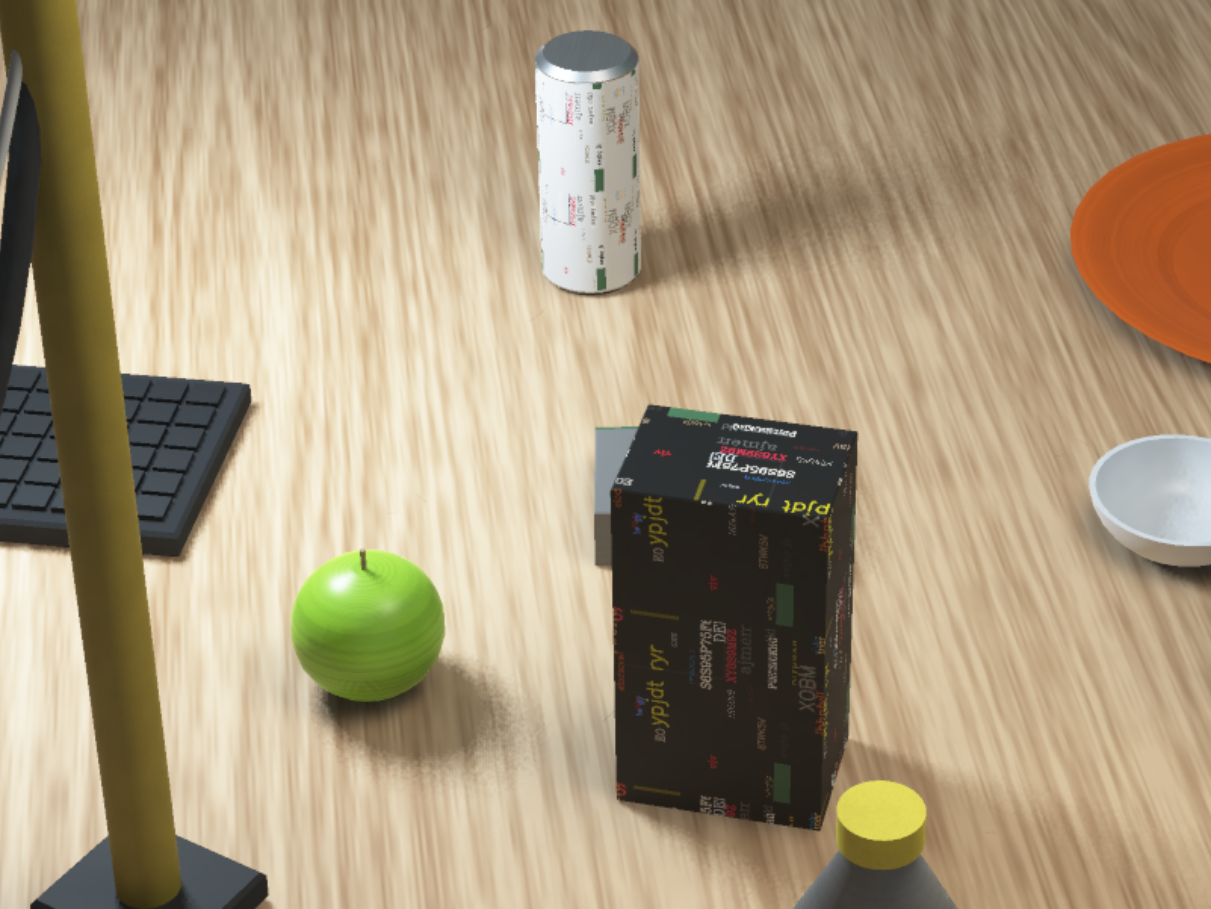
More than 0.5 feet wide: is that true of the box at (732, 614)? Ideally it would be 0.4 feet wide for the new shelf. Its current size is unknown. no
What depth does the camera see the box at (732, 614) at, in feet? 4.2 feet
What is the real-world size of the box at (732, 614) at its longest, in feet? 0.6 feet
